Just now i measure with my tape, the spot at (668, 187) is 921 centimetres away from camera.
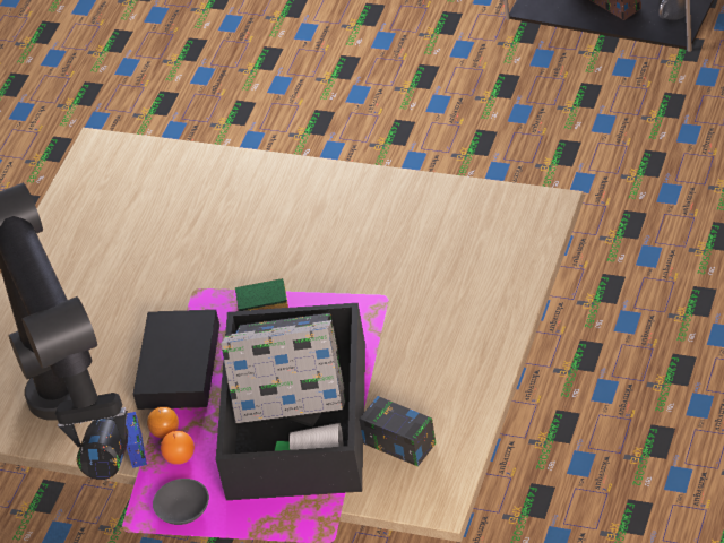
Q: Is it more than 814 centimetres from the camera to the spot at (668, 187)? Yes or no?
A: yes
